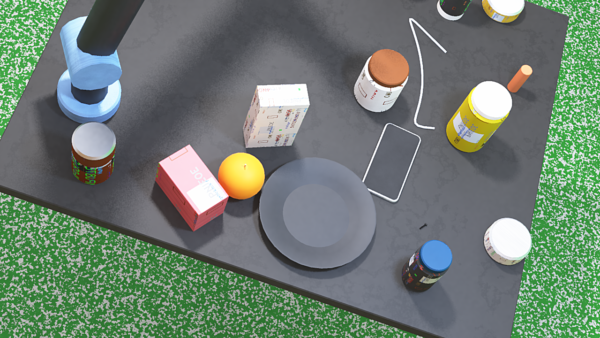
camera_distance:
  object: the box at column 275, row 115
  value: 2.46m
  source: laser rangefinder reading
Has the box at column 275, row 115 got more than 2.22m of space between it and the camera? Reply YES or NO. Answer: YES.
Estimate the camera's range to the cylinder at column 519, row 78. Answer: 2.79m.
